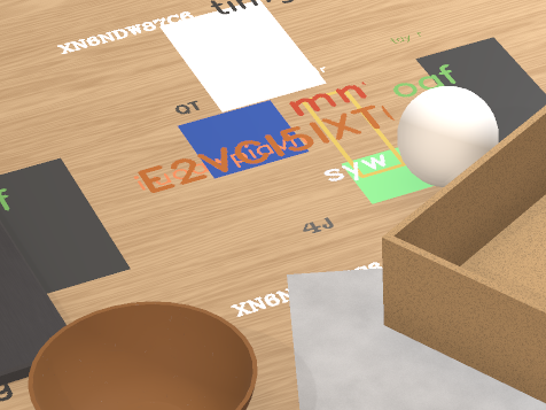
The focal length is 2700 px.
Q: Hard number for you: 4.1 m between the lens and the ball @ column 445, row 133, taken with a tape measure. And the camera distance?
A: It's 4.1 m, as stated.
